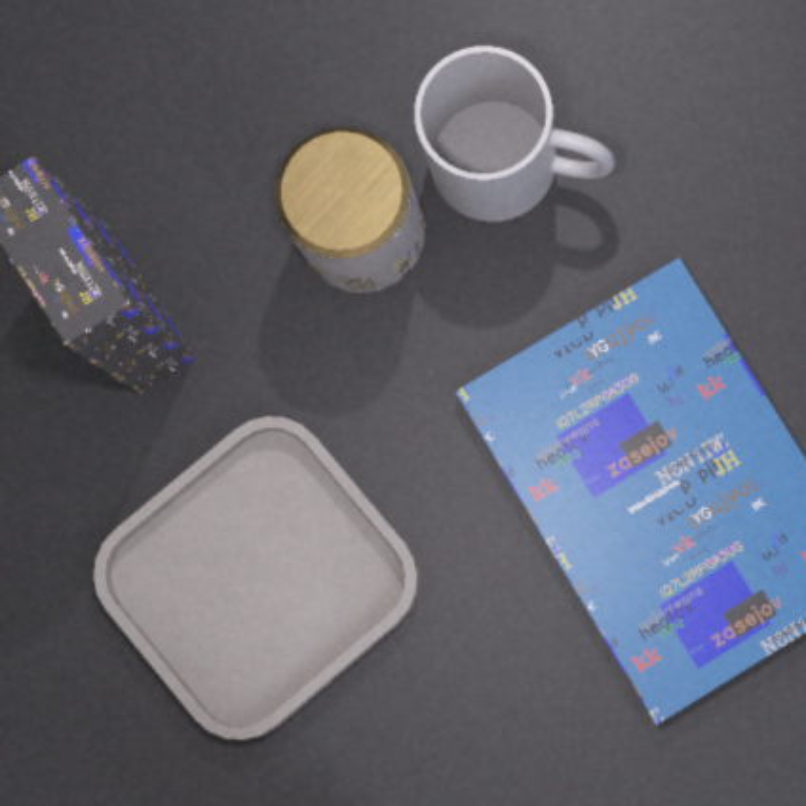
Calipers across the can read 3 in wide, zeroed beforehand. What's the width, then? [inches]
3 in
